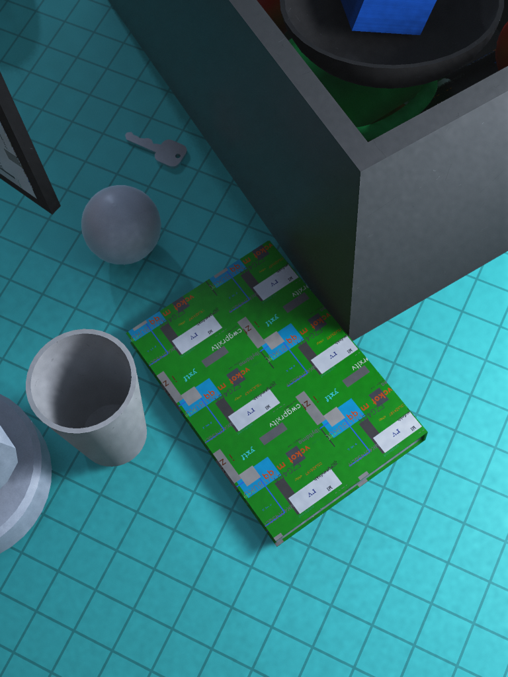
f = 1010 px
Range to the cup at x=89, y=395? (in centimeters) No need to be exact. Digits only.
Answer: 68
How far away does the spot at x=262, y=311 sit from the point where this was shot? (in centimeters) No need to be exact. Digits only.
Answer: 70
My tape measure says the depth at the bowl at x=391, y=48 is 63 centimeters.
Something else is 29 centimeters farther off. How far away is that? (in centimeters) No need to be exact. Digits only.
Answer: 92
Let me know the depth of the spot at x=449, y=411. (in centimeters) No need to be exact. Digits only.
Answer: 68
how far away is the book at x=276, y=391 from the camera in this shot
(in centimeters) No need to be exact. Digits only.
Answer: 68
